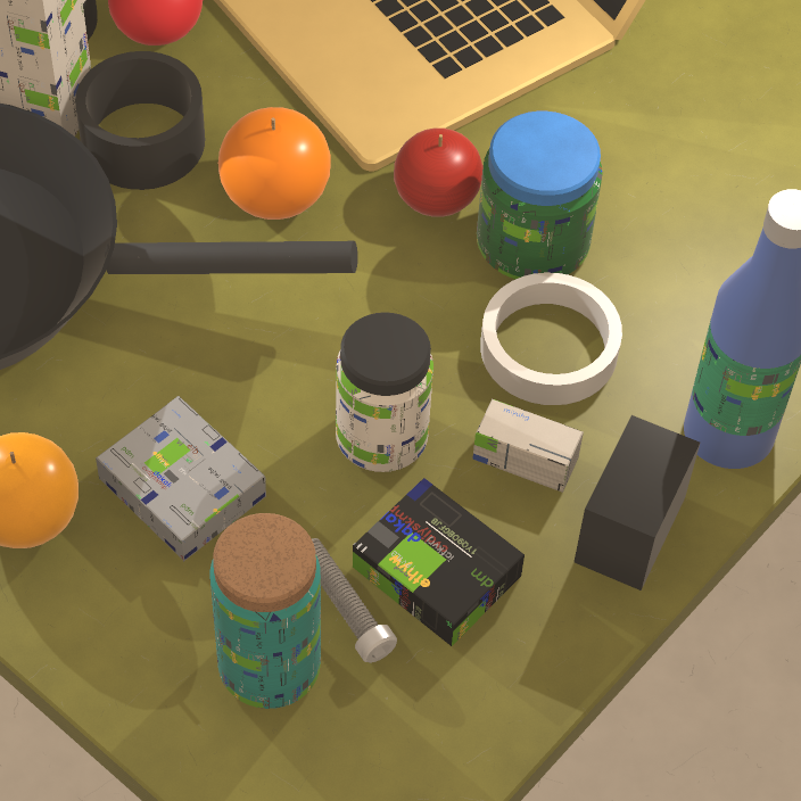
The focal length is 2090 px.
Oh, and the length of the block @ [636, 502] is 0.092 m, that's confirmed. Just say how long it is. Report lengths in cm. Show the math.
Real span = 9.2 cm, as given
So the length is 9.2 cm.
